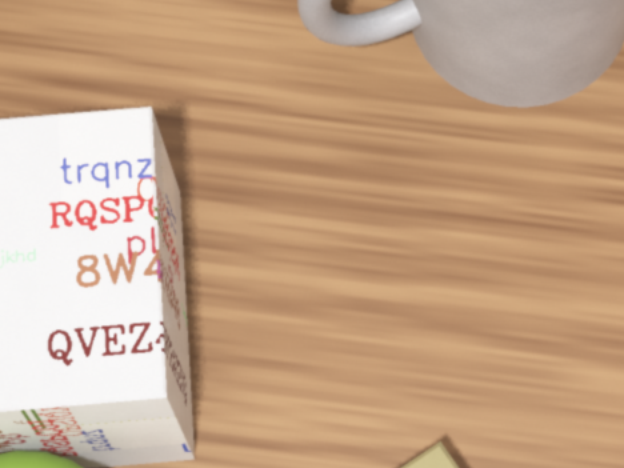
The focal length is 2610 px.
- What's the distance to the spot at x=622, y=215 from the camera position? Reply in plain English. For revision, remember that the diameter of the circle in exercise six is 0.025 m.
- Its depth is about 0.82 m.
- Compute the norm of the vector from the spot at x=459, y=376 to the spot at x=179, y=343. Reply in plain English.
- Roughly 0.089 m.
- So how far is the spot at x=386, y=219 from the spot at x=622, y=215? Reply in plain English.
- My estimate is 0.075 m.
